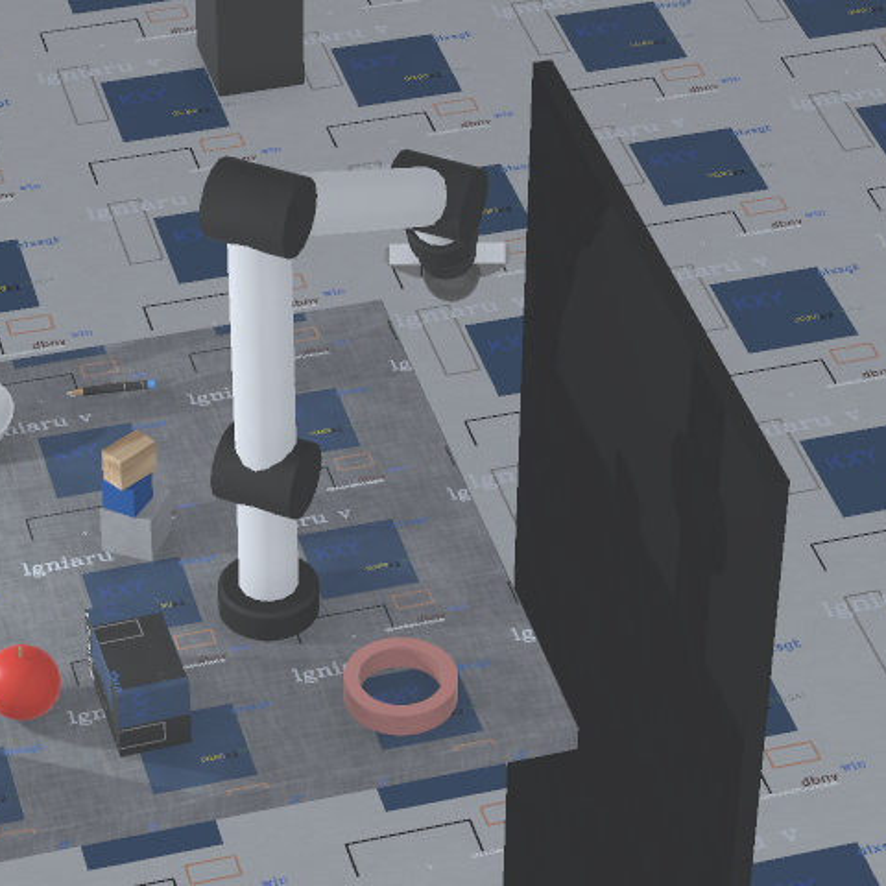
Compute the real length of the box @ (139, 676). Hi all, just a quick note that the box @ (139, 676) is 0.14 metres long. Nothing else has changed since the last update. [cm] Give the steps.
True size ≈ 14.0 cm (your figure)
Answer: 14.0 cm
